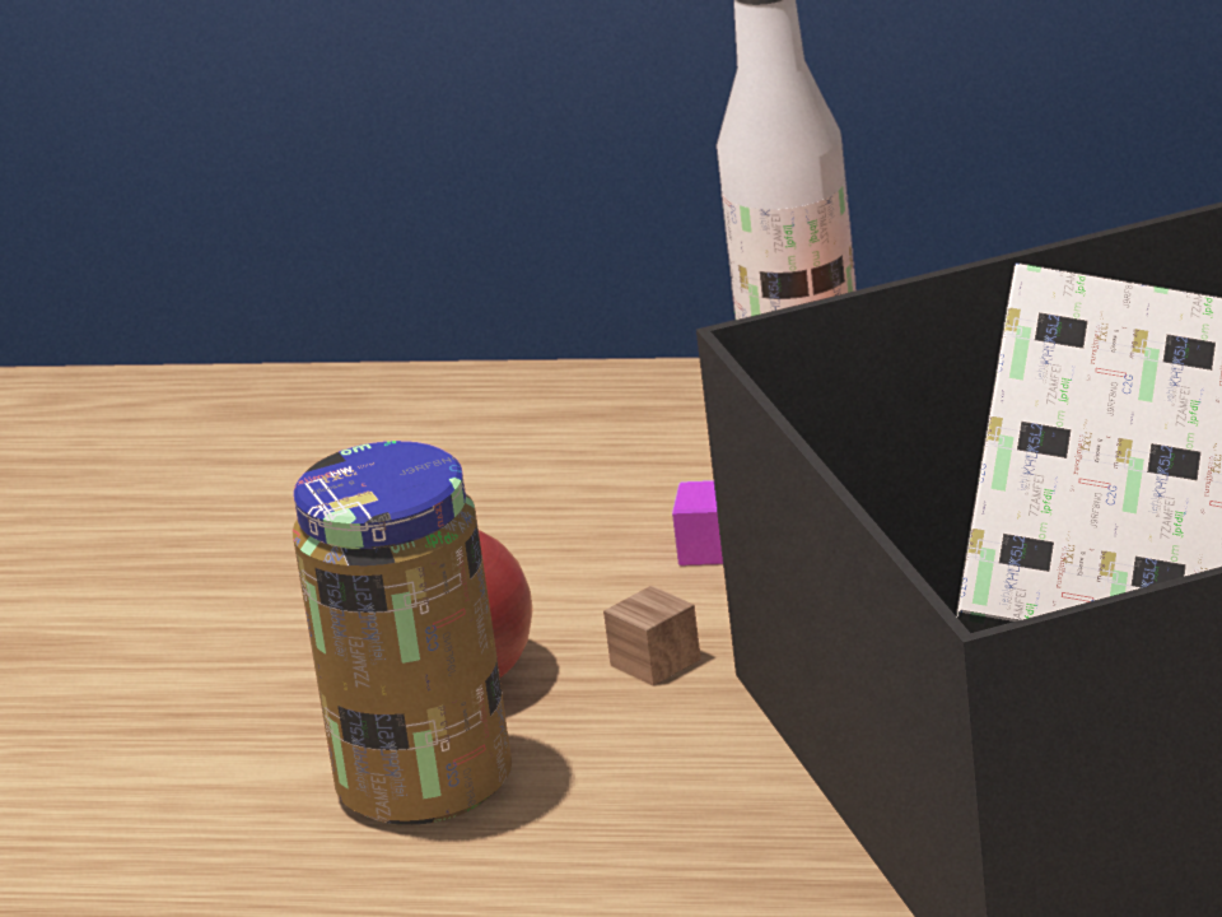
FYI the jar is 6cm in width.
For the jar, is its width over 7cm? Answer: no
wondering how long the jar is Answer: 13cm
